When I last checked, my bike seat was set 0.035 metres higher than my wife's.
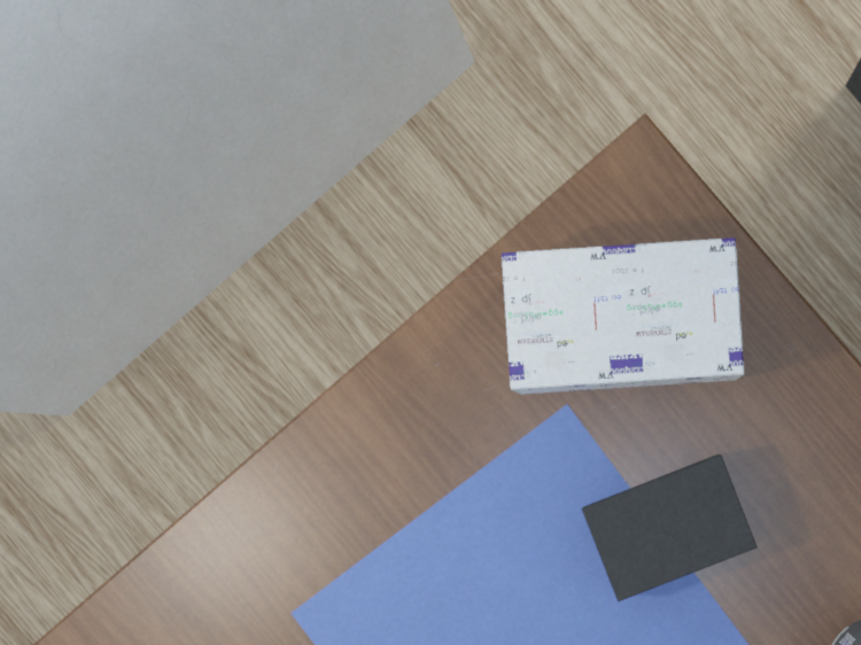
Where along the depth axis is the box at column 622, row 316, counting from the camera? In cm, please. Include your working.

Physical span ≈ 12.4 cm
Endpoints: (506, 324), (739, 308)
Span in pixels = √((739 − 506)² + (324 − 308)²) = 234 px
Focal length ≈ 1580 px
Distance = focal length × physical span / span in pixels = 1580 × 12.4 / 234 = 83.7 cm
